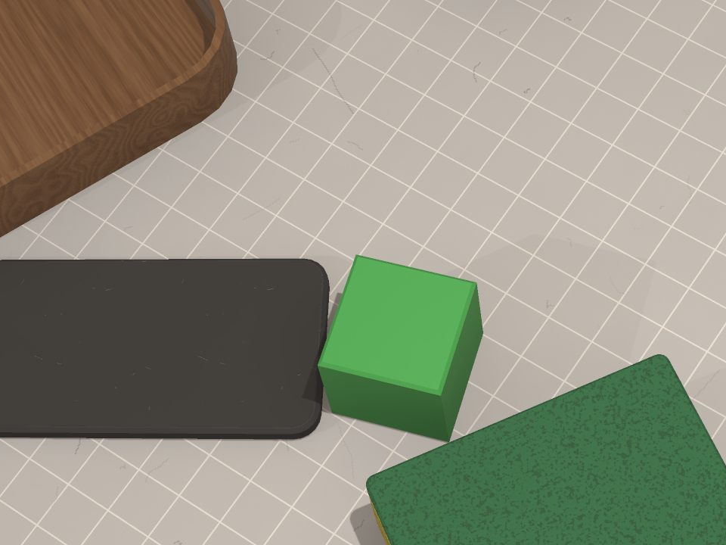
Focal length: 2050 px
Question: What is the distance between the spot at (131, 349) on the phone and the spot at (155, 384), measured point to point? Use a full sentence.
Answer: The distance from the spot at (131, 349) on the phone to the spot at (155, 384) is 1.7 centimetres.

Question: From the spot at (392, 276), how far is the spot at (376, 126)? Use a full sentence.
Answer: The straight-line distance between the spot at (392, 276) and the spot at (376, 126) is 9.9 centimetres.

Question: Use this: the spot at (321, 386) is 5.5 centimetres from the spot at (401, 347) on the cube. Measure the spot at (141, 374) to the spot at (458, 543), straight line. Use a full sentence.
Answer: Taking depth into account, the spot at (141, 374) and the spot at (458, 543) are 15.6 centimetres apart.

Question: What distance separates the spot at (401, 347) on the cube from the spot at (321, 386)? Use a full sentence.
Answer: Measured point to point, the spot at (401, 347) on the cube and the spot at (321, 386) are 5.5 centimetres apart.

